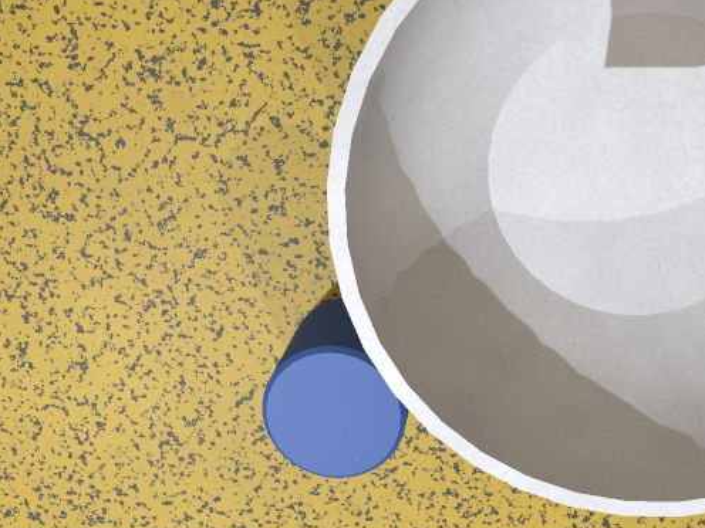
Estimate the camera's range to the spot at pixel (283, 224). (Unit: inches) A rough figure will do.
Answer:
9 in.
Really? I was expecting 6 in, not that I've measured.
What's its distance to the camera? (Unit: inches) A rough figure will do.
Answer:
9 in.
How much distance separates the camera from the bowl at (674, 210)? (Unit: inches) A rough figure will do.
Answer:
8 in.
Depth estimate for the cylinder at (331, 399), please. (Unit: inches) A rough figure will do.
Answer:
8 in.
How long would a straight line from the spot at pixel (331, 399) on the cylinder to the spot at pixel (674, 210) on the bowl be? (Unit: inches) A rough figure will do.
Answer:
3 in.
